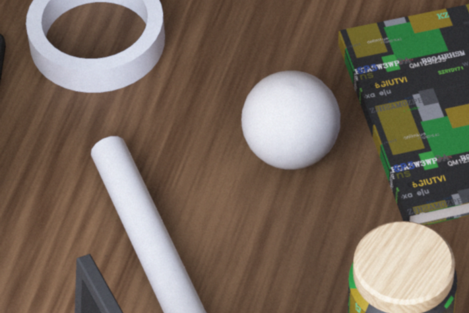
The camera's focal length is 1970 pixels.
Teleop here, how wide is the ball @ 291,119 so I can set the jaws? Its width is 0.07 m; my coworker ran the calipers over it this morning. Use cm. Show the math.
Physical span = 7.0 cm (your figure)
No estimate is needed, so the answer is 7.0 cm.
